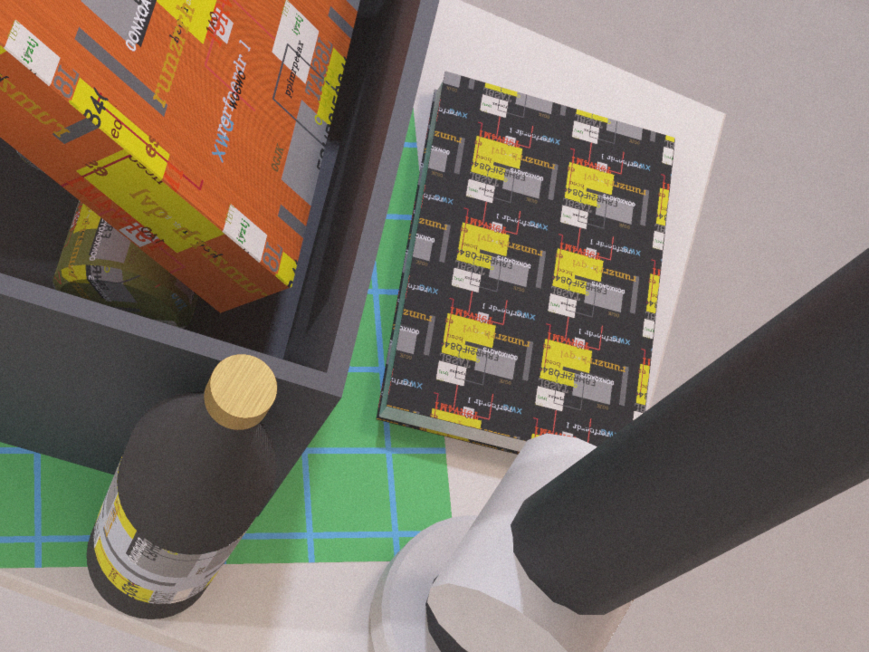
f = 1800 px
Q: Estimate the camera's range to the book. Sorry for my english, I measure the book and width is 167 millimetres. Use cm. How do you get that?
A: Real span = 16.7 cm (your figure)
Edge pixels: (406, 249), (657, 293)
Span in the image = sqrt((657 - 406)**2 + (293 - 249)**2) = 255 px
Distance = focal length * real span / span in the image = 1800 * 16.7 / 255 = 117.9 cm
